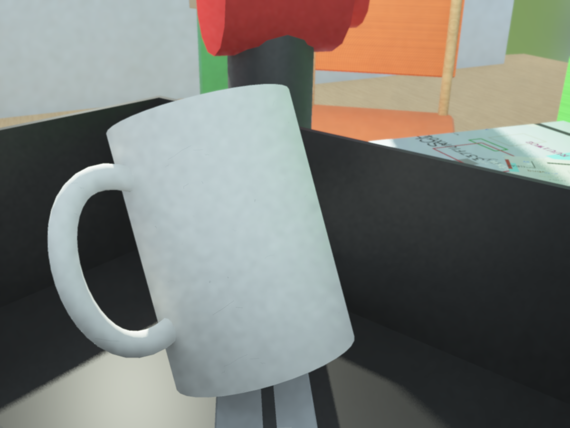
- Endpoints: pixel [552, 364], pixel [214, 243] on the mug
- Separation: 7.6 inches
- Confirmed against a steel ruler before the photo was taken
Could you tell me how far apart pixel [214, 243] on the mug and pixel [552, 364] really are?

7.6 inches

